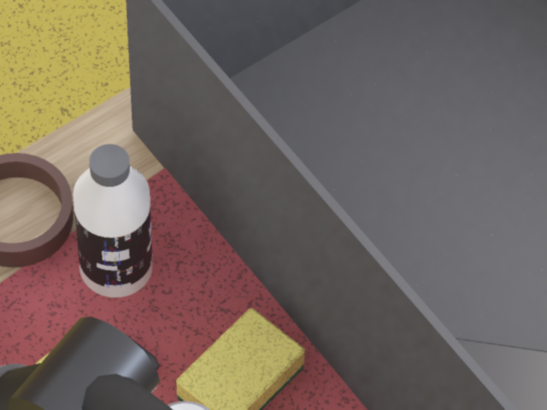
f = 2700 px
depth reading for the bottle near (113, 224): 2.02 m
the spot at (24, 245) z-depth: 2.11 m
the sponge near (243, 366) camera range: 2.05 m
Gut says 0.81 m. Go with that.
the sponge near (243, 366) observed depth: 2.05 m
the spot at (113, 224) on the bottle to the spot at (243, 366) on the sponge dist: 0.15 m
